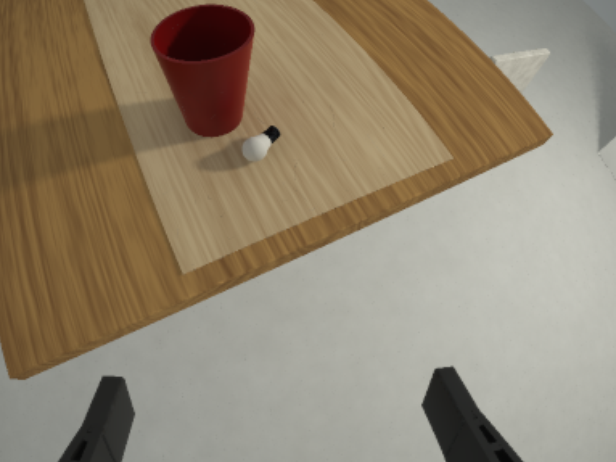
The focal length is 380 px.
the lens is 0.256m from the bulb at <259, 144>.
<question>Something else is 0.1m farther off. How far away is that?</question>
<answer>0.356m.</answer>
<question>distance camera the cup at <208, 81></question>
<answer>0.212m.</answer>
